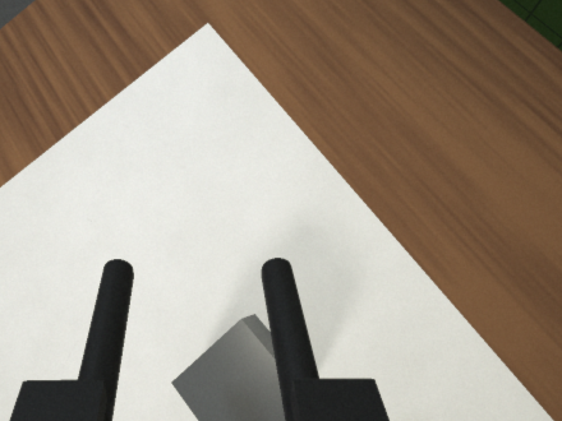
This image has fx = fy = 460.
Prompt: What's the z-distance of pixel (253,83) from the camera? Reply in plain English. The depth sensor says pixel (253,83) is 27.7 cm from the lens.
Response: It's 27.7 cm, as stated.

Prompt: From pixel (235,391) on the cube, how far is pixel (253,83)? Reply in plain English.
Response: Straight line: 17 cm.

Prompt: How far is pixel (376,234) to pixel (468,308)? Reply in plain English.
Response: I get 5.3 cm.

